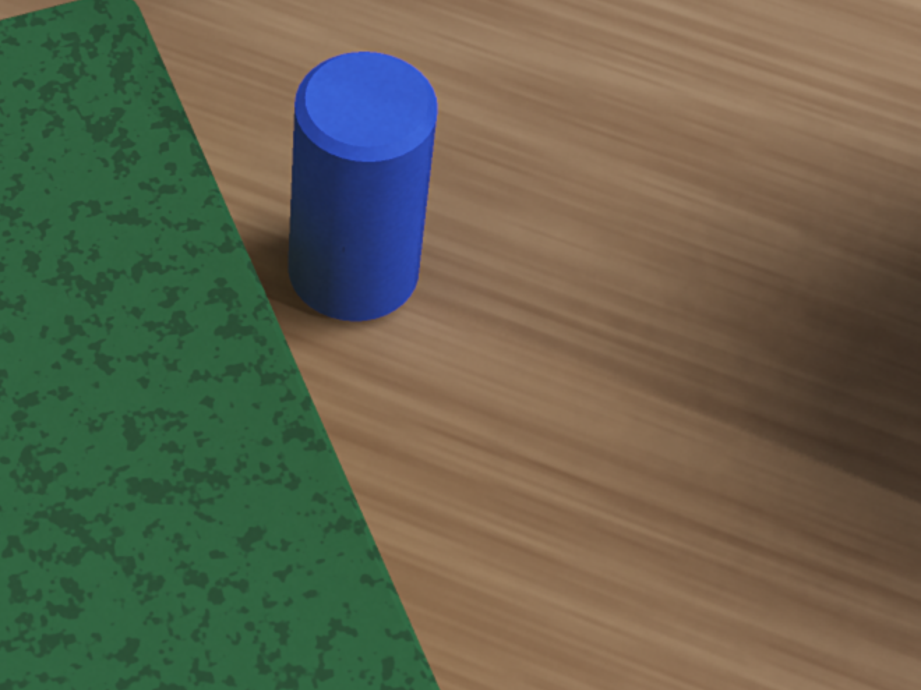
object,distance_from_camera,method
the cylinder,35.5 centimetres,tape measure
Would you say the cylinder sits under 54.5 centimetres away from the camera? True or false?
true
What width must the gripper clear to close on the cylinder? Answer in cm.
2 centimetres
